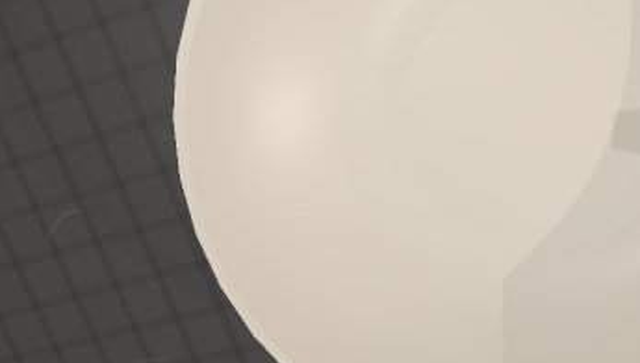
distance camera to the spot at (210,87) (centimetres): 20.7
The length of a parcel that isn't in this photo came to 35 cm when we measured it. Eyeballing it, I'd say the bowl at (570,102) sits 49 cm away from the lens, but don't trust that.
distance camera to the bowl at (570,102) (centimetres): 21.2
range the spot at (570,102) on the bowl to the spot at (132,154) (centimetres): 13.9
